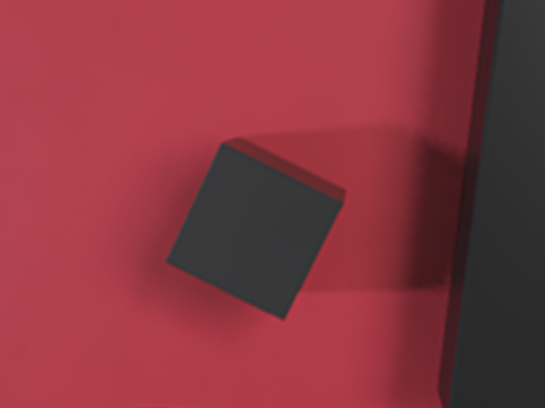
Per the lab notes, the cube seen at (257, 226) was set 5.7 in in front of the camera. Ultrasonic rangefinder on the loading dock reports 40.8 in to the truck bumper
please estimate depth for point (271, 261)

5.7 in from the camera.

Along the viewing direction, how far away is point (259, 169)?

Depth: 5.7 in.

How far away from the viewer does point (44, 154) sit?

The depth is 6.7 in.

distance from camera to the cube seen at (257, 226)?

Depth: 5.7 in.

